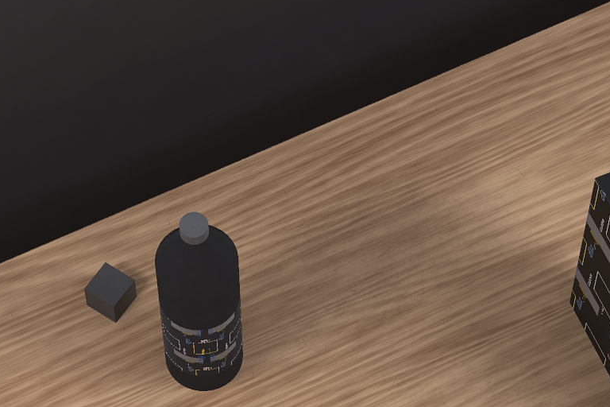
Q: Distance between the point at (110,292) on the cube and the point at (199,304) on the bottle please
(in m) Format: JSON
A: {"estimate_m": 0.23}
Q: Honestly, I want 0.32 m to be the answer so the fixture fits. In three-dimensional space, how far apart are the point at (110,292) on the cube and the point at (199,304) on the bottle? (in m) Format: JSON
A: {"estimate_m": 0.23}
